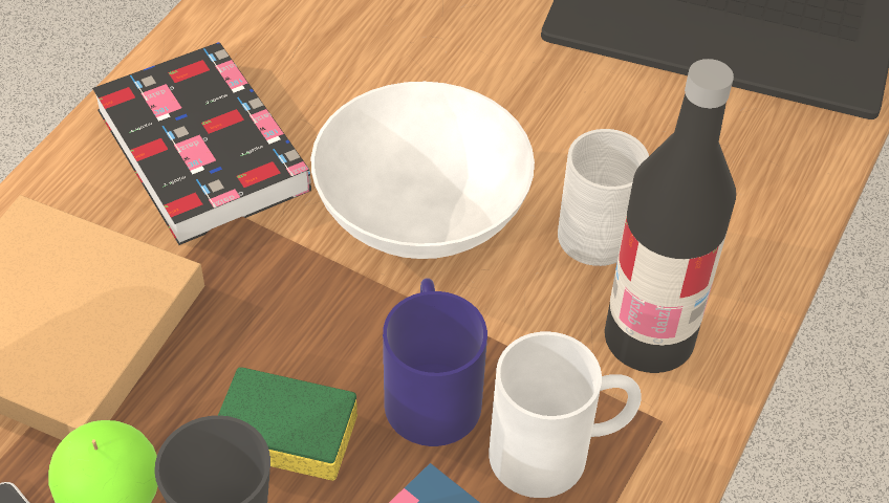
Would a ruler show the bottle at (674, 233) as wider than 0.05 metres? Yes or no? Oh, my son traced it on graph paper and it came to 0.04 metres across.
No.
